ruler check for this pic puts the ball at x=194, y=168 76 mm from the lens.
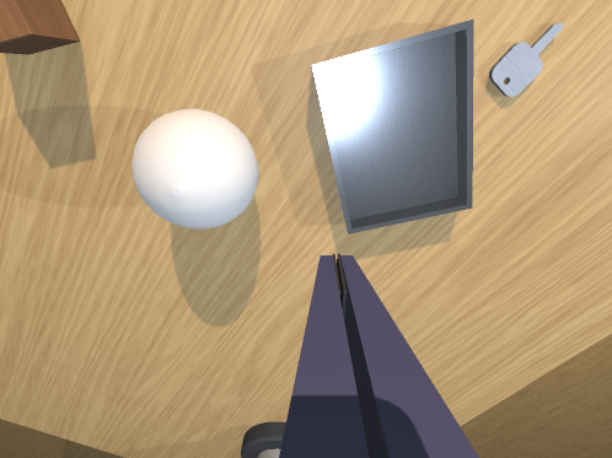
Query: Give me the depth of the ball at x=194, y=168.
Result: That's 76 mm.
